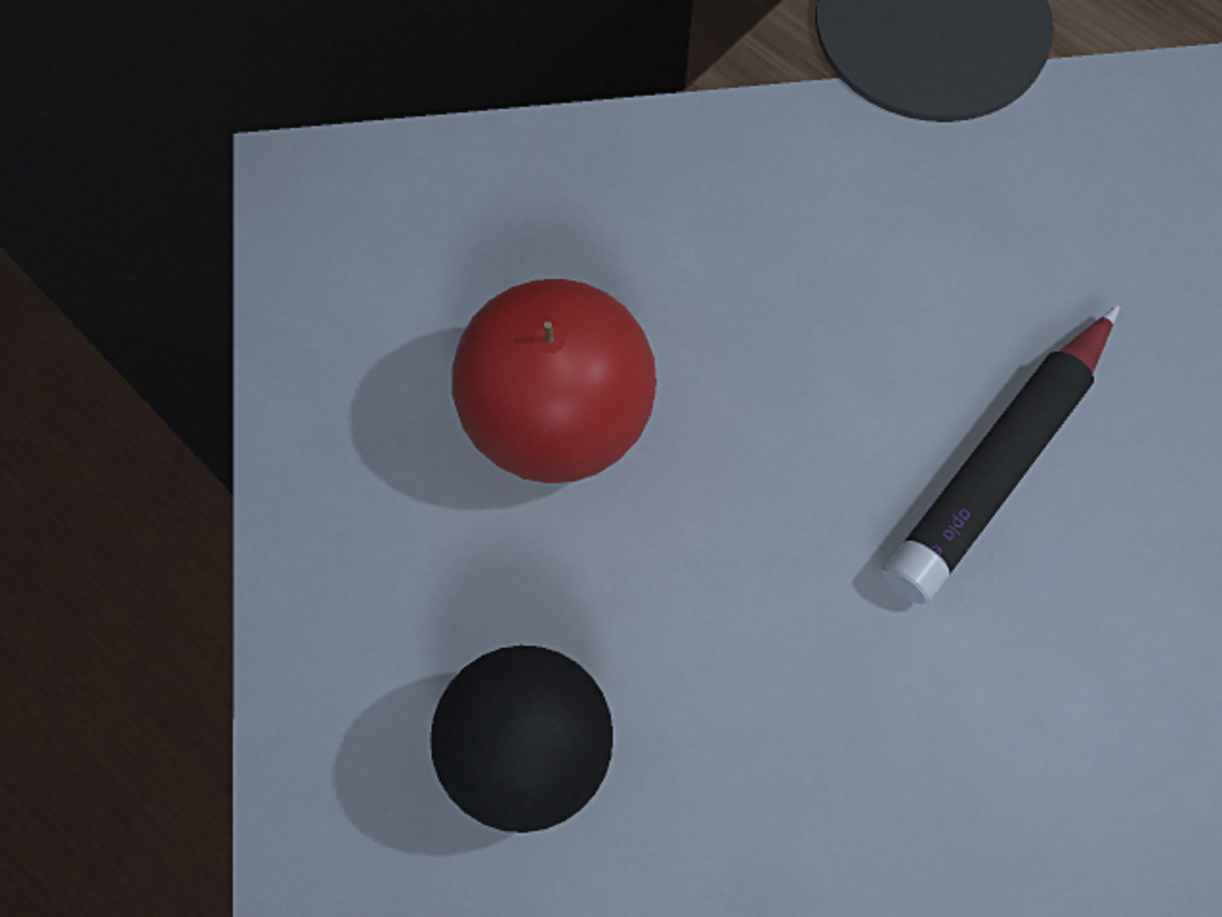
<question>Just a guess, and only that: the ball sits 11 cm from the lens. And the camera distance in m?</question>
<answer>0.343 m</answer>
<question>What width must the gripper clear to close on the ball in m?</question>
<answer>0.054 m</answer>
